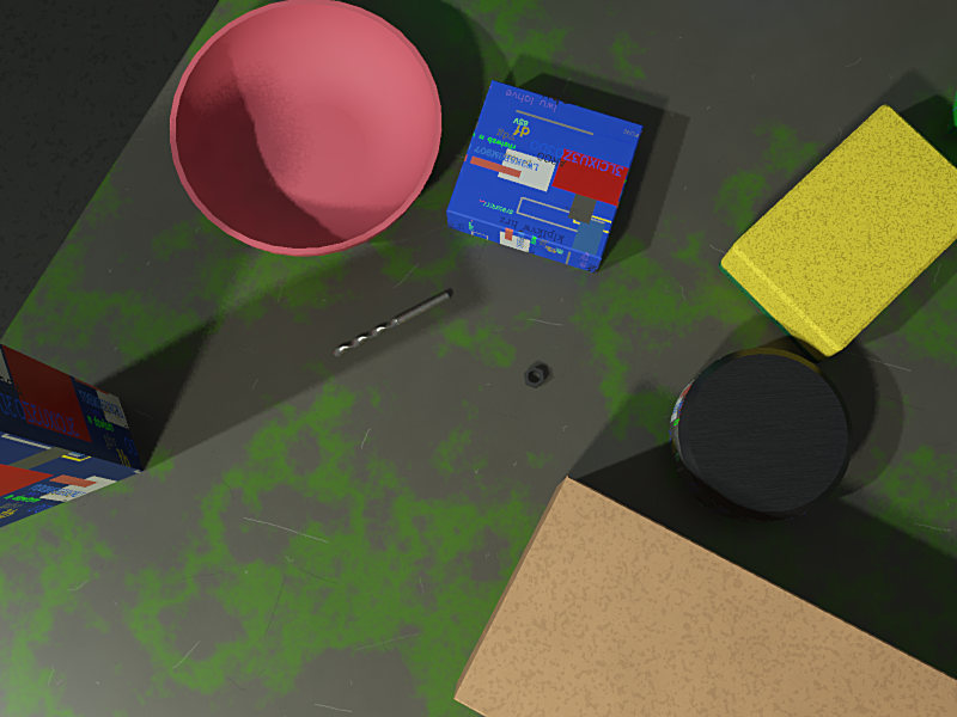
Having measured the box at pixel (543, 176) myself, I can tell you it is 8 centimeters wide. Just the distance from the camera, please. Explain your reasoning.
True size = 8.0 cm (from the question)
Endpoints: (467, 152), (619, 199)
Size in the image = sqrt((619 - 467)^2 + (199 - 152)^2) = 159 px
Focal length ≈ 1070 px
Depth = focal length * true size / size in the image = 1070 * 8.0 / 159 = 53.8 cm
